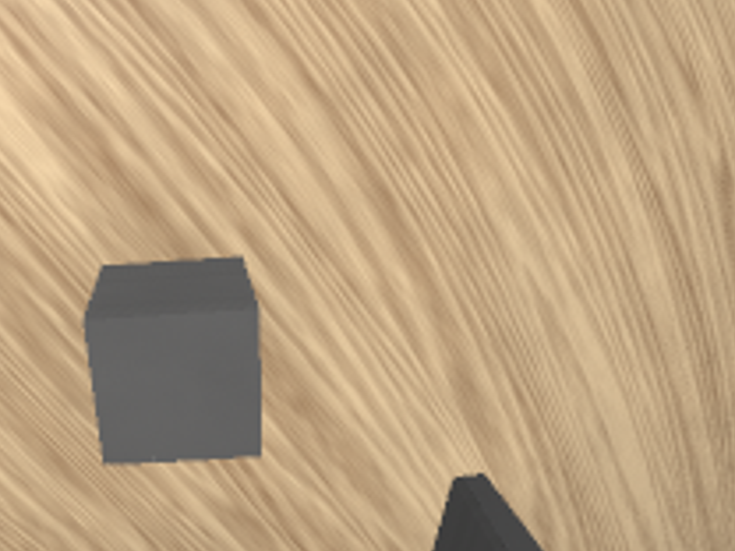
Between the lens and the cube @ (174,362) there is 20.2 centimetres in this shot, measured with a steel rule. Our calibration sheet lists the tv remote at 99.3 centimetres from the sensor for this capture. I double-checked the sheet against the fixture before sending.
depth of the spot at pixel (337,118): 24.8 centimetres
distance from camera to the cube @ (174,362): 20.2 centimetres
